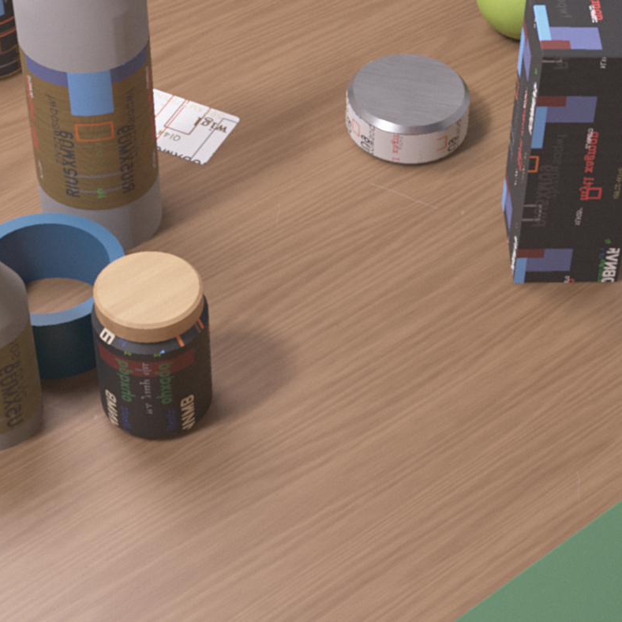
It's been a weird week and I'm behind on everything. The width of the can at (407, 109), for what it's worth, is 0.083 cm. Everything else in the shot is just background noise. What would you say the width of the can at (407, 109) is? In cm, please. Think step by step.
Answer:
0.083 cm can't be right, so I'll go by the picture.
Depth ≈ 123.4 cm
Endpoints: (347, 107), (468, 110)
Span in the image = sqrt((468 - 347)^2 + (110 - 107)^2) = 121 px
Focal length ≈ 1800 px
Real span = depth * span in the image / focal length = 123.4 * 121 / 1800 = 8.3 cm
